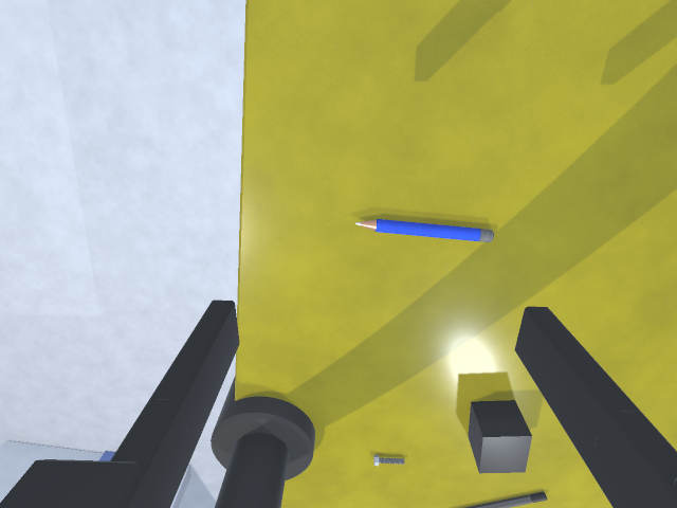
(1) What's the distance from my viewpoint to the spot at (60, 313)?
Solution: Close to 50 inches.
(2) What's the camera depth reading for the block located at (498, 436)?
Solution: Maybe 11.3 inches.
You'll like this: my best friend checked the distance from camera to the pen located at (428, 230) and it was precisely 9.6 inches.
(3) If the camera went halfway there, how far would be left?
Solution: That would be 4.8 inches.
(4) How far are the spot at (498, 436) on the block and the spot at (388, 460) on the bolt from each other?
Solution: Straight line: 4.3 inches.
